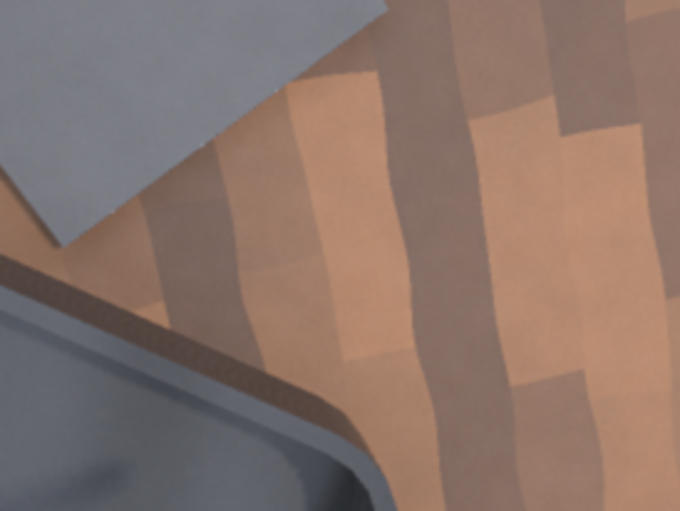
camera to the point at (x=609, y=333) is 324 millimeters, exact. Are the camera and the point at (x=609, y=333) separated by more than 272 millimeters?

Yes

